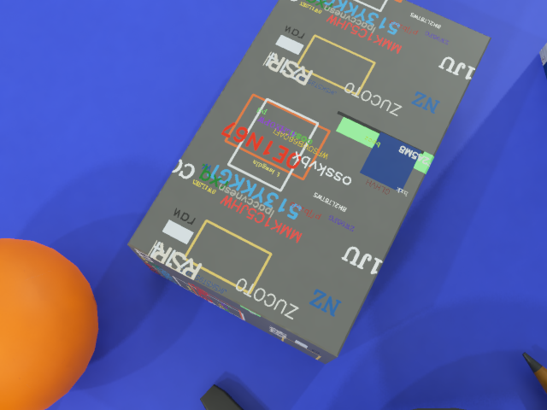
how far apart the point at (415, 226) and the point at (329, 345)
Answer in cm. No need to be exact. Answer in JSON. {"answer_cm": 11}
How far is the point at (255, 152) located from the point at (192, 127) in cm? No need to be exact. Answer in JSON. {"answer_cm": 8}
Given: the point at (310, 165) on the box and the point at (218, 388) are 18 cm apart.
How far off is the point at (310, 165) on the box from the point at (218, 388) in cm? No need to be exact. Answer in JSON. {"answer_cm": 18}
